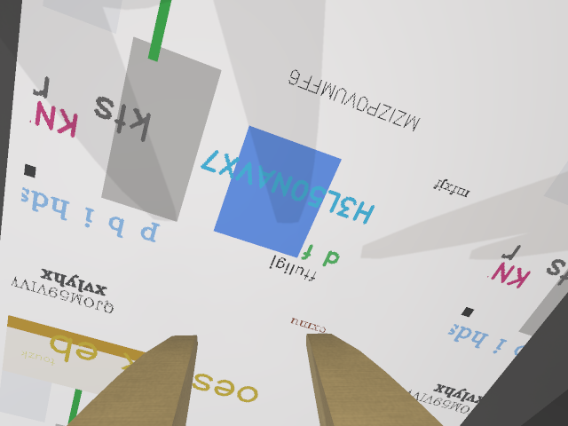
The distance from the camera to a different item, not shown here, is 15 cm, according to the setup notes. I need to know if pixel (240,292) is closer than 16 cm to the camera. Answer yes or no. yes
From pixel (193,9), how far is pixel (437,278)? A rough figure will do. The direct distance between pixel (193,9) and pixel (437,278) works out to 13 cm.
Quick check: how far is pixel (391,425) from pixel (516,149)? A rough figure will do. A string stretched from pixel (391,425) to pixel (516,149) would measure 10 cm.
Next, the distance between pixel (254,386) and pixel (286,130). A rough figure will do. The straight-line distance between pixel (254,386) and pixel (286,130) is 11 cm.
